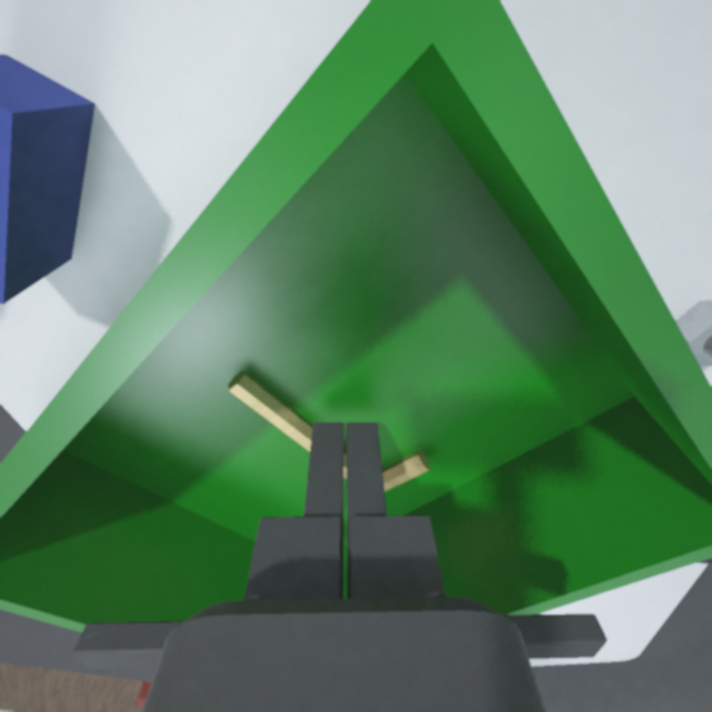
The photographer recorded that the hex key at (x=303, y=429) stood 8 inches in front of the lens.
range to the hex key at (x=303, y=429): 8 inches
